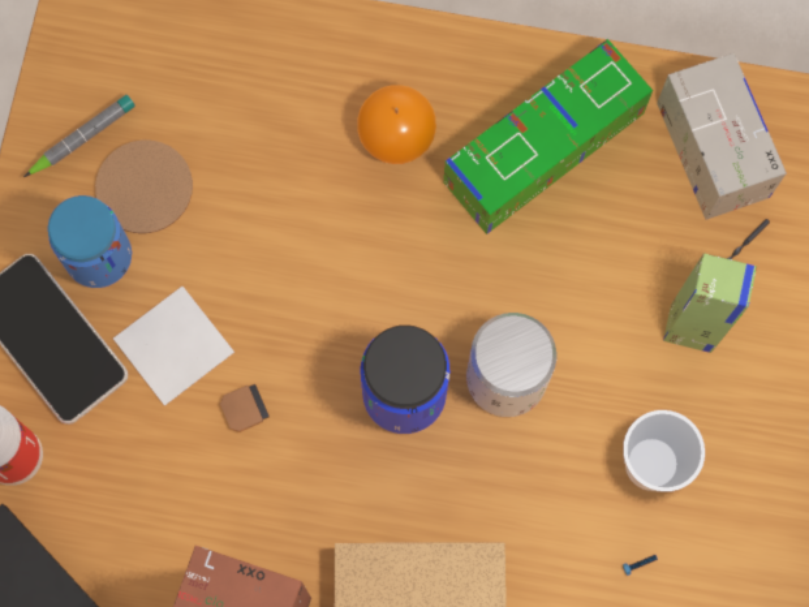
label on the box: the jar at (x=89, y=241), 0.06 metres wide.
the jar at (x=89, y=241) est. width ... 0.06 metres.
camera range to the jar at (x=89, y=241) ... 1.57 metres.
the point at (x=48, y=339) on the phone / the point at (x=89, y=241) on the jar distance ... 0.12 metres.
